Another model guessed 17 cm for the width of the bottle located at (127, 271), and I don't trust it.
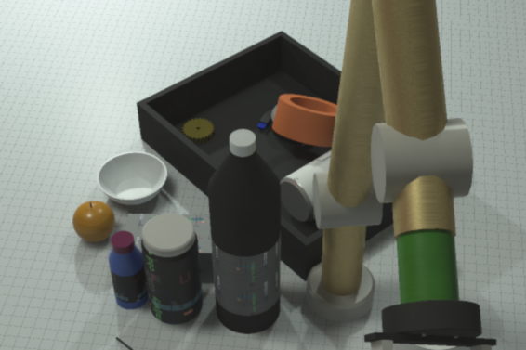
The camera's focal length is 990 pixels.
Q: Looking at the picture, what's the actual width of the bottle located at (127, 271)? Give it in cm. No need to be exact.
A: around 4 cm
